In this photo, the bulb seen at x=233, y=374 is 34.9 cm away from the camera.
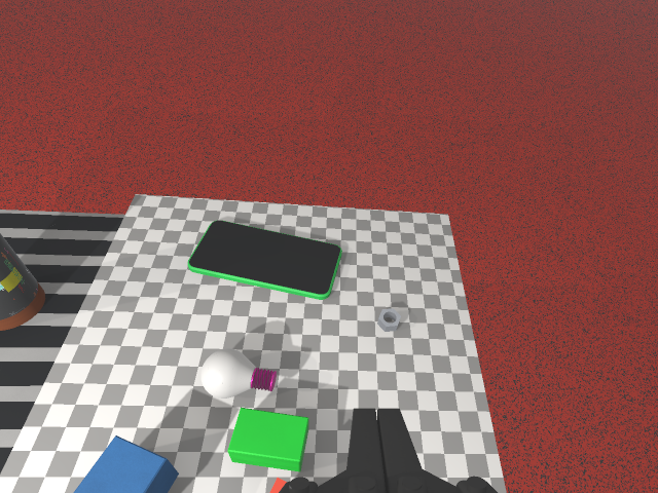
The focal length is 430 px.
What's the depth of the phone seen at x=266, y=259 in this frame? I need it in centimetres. 46.1 cm from the camera.
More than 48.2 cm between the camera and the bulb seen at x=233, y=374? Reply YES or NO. NO
